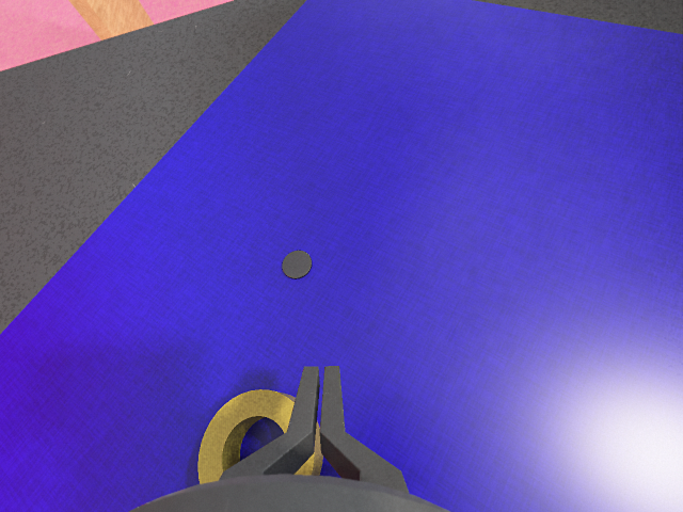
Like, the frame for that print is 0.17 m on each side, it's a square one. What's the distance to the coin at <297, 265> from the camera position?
roughly 0.215 m
